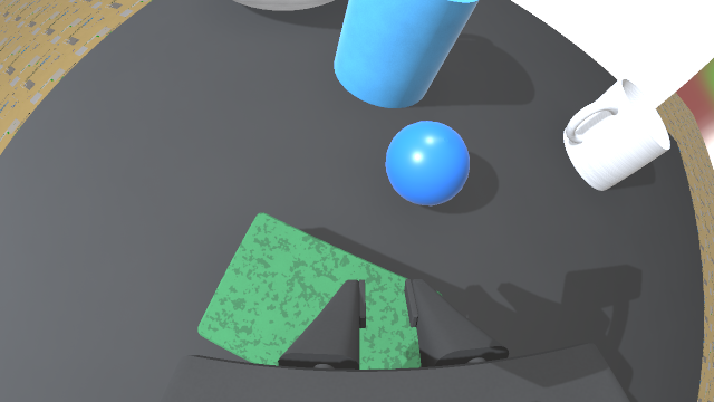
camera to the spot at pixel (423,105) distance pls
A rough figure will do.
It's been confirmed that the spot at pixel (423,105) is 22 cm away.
That's 22 cm.
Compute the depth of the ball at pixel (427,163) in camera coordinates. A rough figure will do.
Depth: 15 cm.
